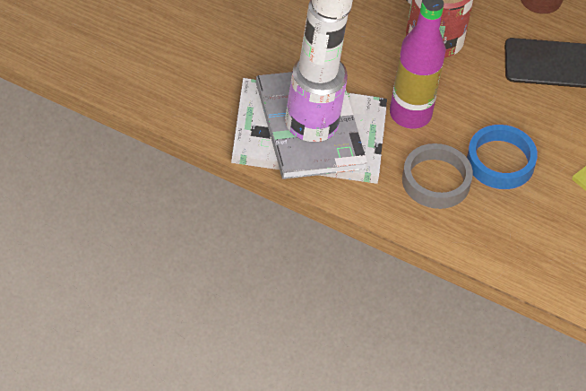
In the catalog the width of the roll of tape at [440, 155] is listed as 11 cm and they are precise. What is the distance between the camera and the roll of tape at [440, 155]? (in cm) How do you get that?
Real size = 11.0 cm, as given
Endpoints: (403, 169), (471, 182)
Apparent size = sqrt((471 - 403)**2 + (182 - 169)**2) = 69 px
Focal length ~ 3740 px
Distance = focal length * real size / apparent size = 3740 * 11.0 / 69 = 596.2 cm
